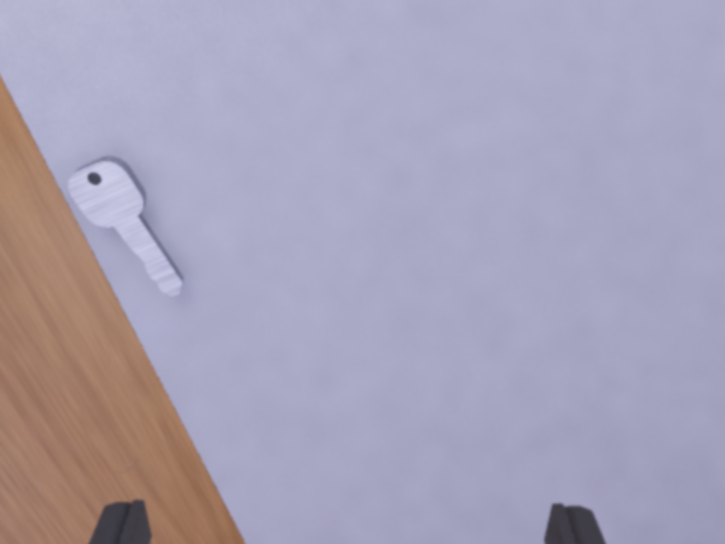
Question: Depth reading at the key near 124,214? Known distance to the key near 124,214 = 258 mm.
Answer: No need to estimate: it's 258 mm.

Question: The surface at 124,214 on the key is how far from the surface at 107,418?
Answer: I get 109 mm.

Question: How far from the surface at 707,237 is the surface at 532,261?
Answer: I get 63 mm.

